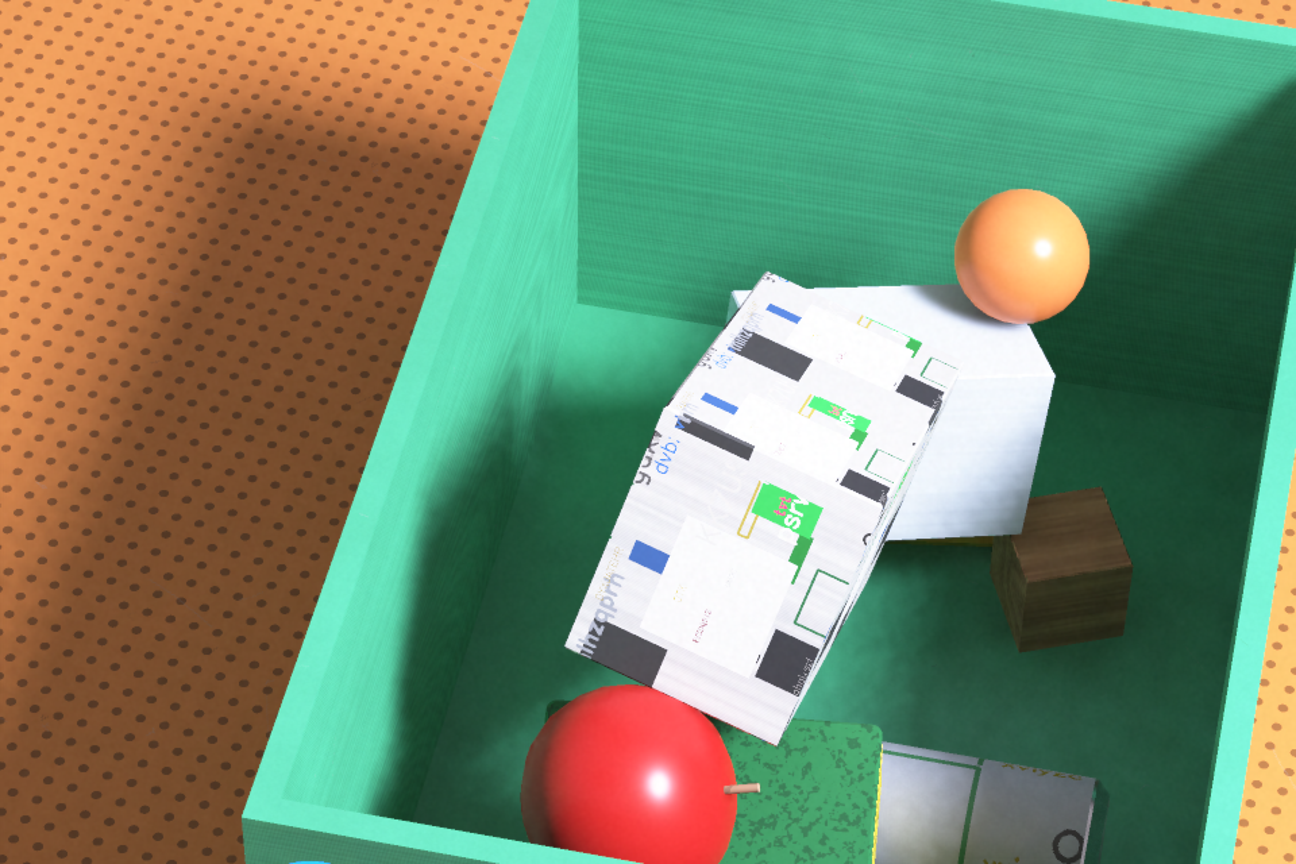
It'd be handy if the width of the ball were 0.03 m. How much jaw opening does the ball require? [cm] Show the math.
Distance ≈ 137.3 cm
Edge pixels: (955, 256), (1088, 256)
Span in pixels = 1088 - 955 = 133 px
Focal length ≈ 4350 px
True span = distance * span in pixels / focal length = 137.3 * 133 / 4350 = 4.2 cm
